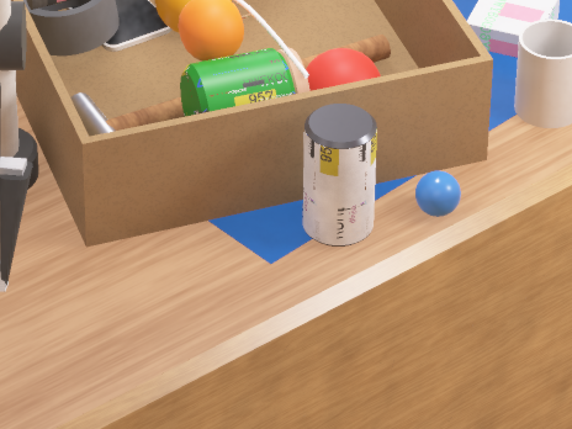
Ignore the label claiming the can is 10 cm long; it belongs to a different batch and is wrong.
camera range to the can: 259 cm
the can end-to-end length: 13 cm
